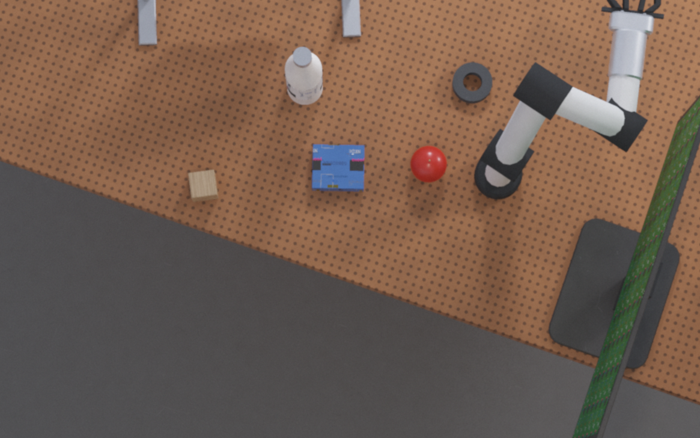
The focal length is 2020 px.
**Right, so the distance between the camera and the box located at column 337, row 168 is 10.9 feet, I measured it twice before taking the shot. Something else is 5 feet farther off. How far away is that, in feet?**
15.9

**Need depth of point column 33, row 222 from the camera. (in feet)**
13.4

